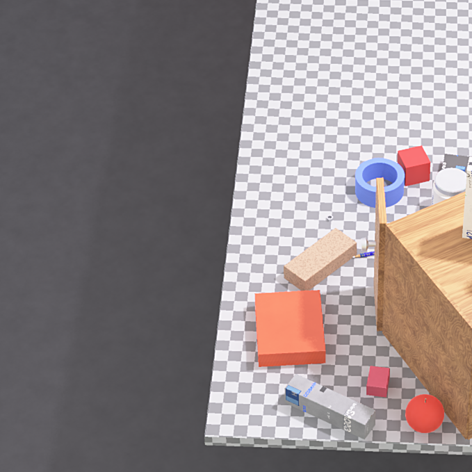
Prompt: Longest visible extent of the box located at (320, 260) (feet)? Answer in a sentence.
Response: The span of the box located at (320, 260) along its longest direction is 0.5 feet.

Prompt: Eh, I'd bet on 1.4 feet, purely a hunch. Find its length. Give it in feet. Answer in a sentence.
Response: Along its longest axis, the box located at (320, 260) measures 0.5 feet.

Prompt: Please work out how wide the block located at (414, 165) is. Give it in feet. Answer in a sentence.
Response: The width of the block located at (414, 165) is 0.2 feet.

